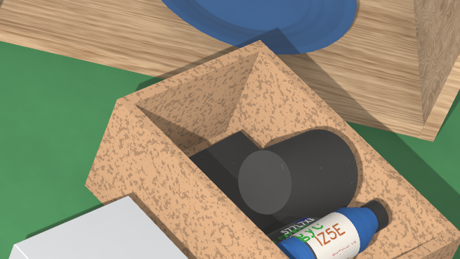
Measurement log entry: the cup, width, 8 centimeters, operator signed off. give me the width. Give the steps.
True span: about 8.0 cm (given)
Answer: 8.0 cm
